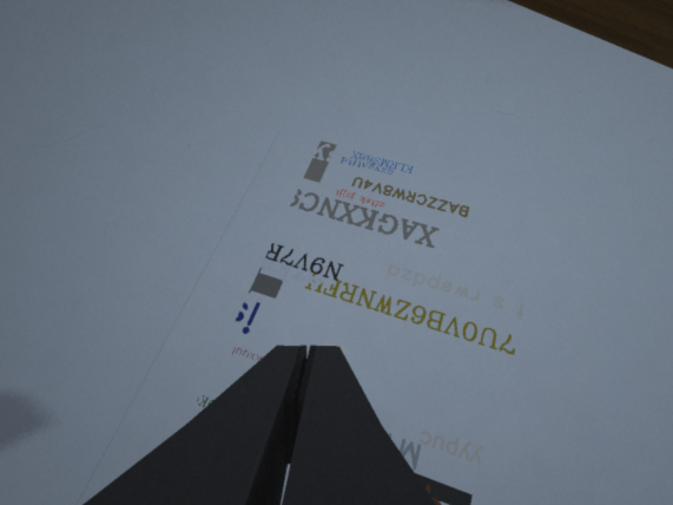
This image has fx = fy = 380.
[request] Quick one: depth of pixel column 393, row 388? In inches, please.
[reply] about 7.1 inches
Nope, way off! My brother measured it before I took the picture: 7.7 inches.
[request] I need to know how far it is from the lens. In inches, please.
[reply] 7.7 inches
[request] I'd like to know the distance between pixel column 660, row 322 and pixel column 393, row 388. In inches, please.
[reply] about 6.1 inches
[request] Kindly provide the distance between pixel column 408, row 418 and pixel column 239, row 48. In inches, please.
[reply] about 12.1 inches
